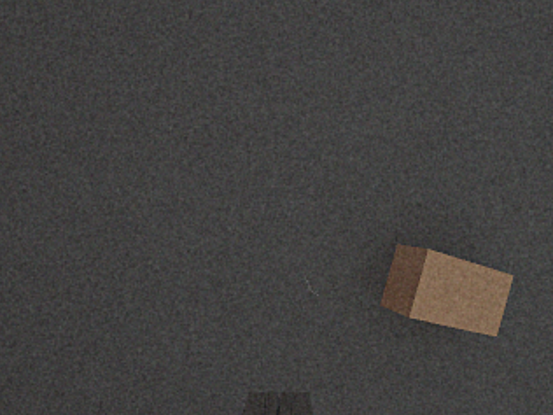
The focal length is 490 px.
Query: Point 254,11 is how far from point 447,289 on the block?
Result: About 16 centimetres.
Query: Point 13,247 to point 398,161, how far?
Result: About 18.9 centimetres.
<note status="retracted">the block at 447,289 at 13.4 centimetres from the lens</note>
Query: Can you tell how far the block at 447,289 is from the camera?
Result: About 21.7 centimetres.
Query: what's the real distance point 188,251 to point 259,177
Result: About 4.7 centimetres.
